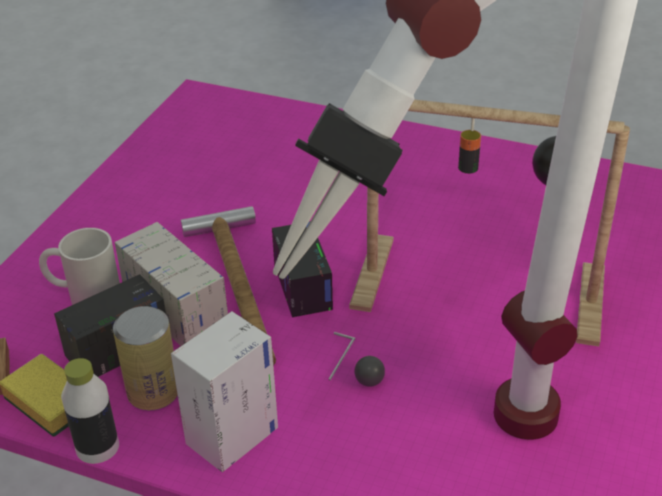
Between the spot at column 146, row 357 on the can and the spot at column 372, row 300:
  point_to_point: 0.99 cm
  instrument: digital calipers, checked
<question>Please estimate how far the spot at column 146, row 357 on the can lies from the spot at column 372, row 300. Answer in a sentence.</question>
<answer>About 34.2 cm, going by the photo. Is 0.99 cm a typo?</answer>
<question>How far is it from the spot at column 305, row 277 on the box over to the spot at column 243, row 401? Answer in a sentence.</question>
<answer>They're about 24.7 cm apart.</answer>
